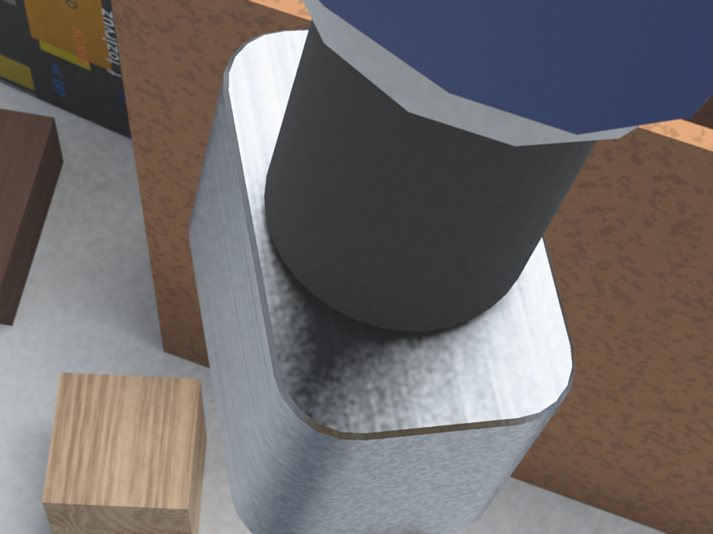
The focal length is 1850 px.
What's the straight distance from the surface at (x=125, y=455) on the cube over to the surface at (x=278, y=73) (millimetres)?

approx. 270 mm

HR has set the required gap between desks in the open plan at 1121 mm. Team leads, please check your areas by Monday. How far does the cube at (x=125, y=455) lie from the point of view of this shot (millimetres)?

approx. 590 mm

